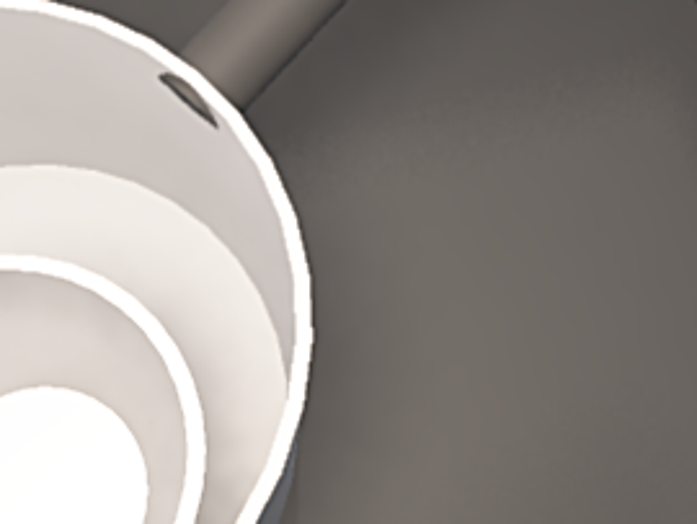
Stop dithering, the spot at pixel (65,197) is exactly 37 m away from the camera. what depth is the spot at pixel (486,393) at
36 cm
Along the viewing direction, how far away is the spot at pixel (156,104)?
32 cm
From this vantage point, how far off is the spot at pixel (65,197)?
Roughly 37 cm. The 37 m figure must have the wrong number or unit.
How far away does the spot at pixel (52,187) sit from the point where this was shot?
38 cm
